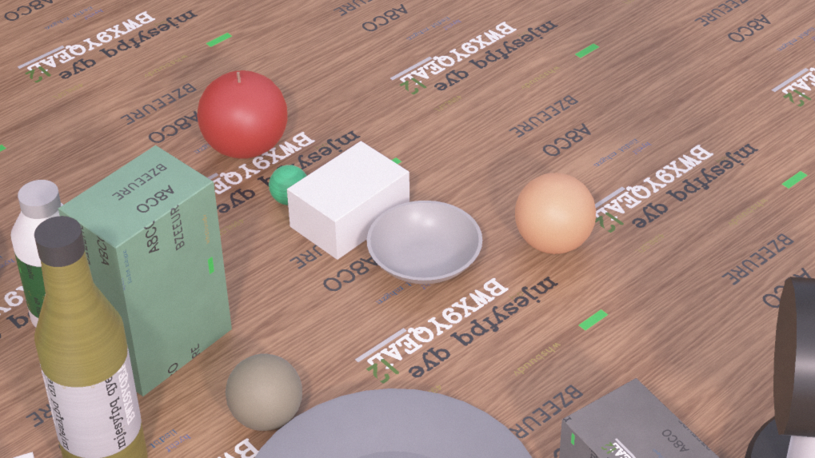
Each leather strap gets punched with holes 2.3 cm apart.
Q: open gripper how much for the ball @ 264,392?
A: 5.5 cm
